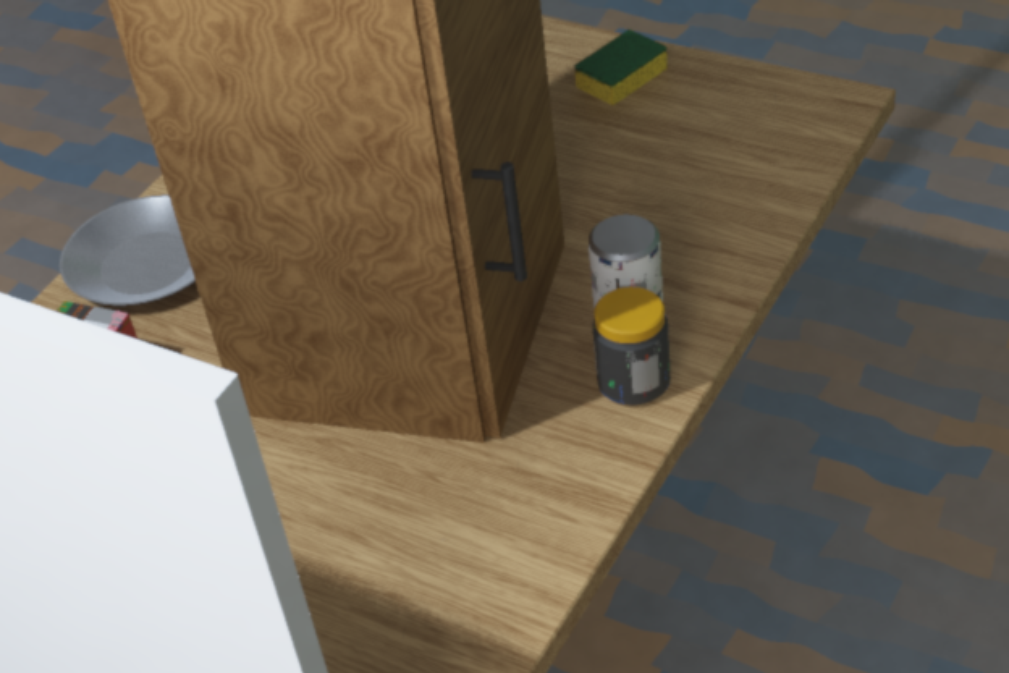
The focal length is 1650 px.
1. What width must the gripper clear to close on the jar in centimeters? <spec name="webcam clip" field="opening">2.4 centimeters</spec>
7 centimeters
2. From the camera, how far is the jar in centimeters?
148 centimeters
